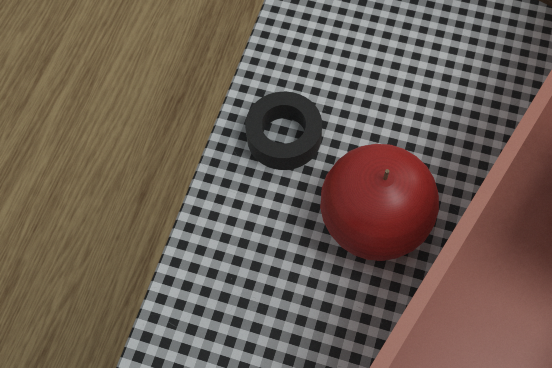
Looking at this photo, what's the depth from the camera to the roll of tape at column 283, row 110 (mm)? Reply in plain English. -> Approximately 503 millimetres.
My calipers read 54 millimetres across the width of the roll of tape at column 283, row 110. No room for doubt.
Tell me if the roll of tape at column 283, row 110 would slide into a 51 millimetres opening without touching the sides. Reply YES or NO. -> NO
